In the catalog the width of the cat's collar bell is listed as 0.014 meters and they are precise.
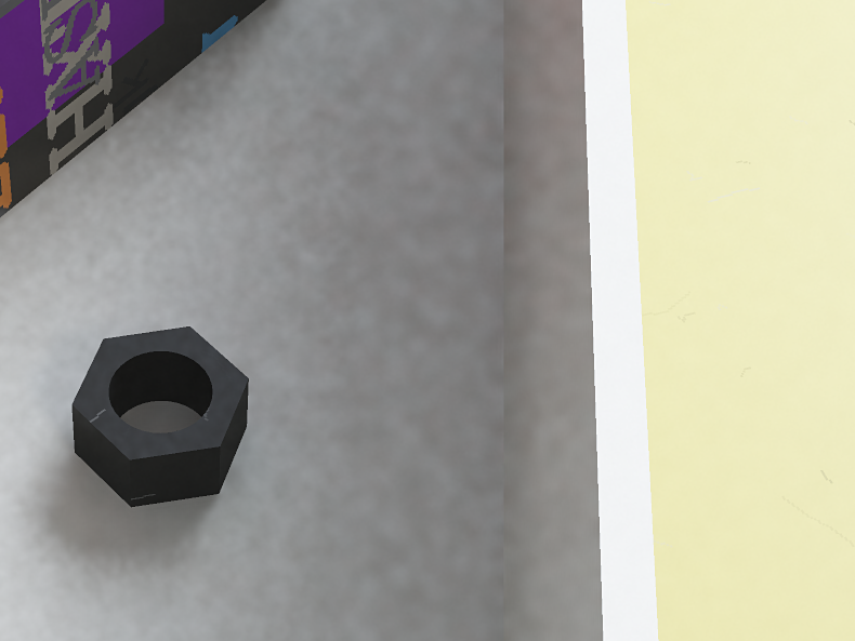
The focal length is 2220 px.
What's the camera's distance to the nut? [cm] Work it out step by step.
True size ≈ 2.2 cm
Opposite edges: (74, 429), (247, 404)
Apparent size = √((247 − 74)² + (429 − 404)²) = 175 px
Depth = focal length × true size / apparent size = 2220 × 2.2 / 175 = 27.9 cm
